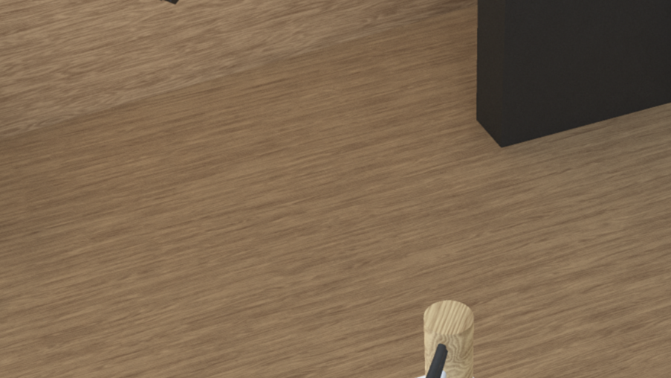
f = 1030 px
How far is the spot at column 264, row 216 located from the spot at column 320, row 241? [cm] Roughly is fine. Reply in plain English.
Around 17cm, point to point.
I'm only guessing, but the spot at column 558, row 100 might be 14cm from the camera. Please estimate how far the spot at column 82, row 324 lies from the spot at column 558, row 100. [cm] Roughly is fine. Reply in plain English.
approx 125cm
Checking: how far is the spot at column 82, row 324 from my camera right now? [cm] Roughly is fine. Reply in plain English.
Around 216cm.
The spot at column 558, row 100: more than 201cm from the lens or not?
yes
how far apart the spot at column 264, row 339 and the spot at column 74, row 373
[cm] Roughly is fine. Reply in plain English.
Approximately 39cm.
